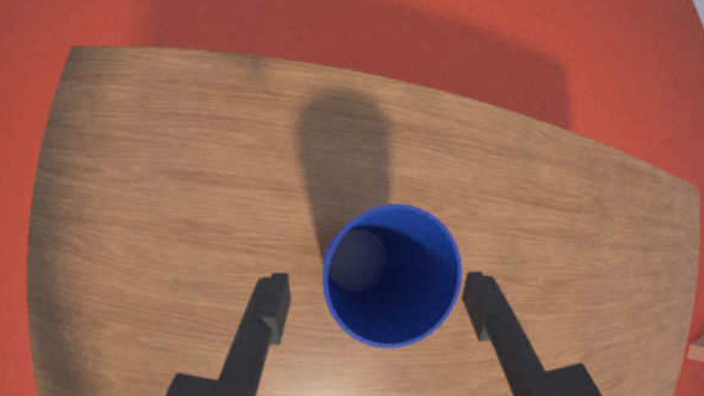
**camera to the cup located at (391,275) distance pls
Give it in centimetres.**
~29.4 cm.

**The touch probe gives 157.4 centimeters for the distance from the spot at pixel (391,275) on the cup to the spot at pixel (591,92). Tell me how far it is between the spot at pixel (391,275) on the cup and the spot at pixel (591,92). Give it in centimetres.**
157.4 cm.

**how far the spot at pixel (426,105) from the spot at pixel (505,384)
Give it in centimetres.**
~34.6 cm.

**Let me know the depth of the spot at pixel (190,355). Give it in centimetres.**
~26.9 cm.

